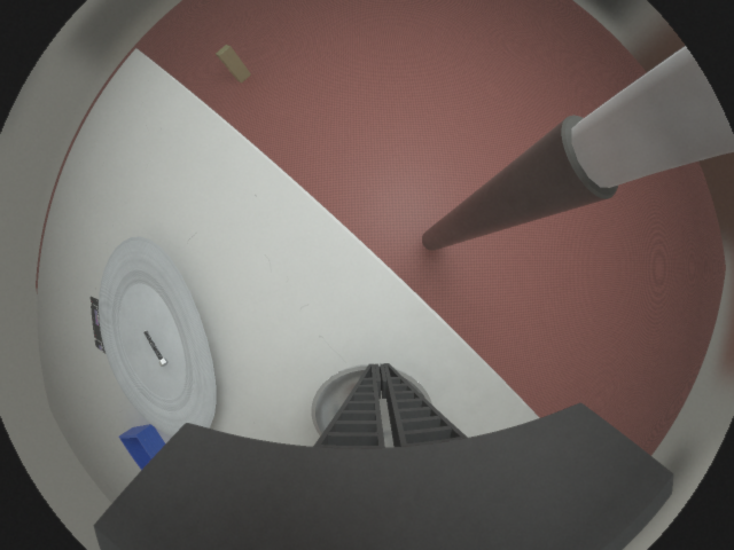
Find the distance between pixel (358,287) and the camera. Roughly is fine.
18 centimeters from the camera.
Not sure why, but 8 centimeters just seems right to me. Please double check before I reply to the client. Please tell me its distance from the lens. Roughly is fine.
I'd say 18 centimeters.
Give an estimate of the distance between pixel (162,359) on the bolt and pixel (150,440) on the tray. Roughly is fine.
Approximately 16 centimeters.
